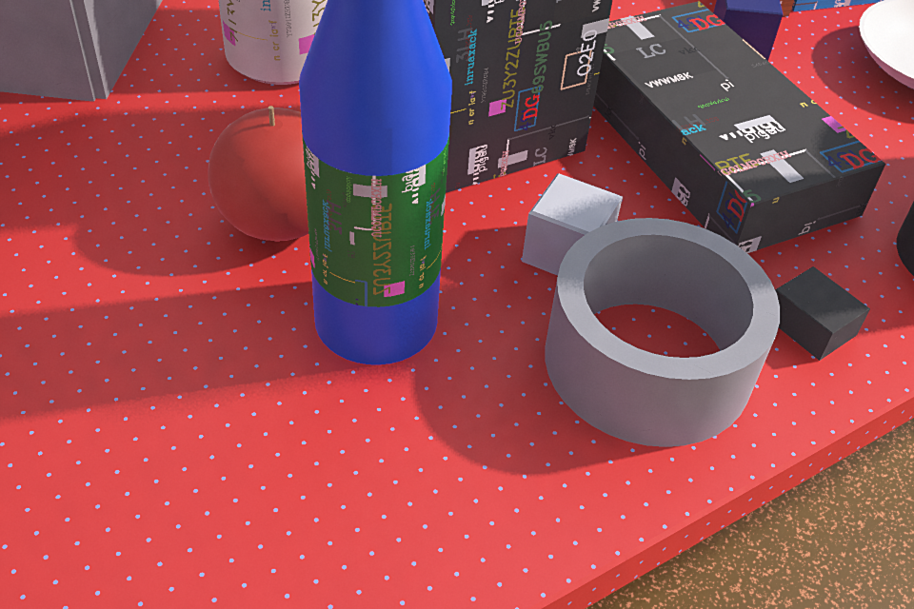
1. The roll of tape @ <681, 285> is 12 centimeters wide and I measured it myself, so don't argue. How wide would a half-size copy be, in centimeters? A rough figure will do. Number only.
6
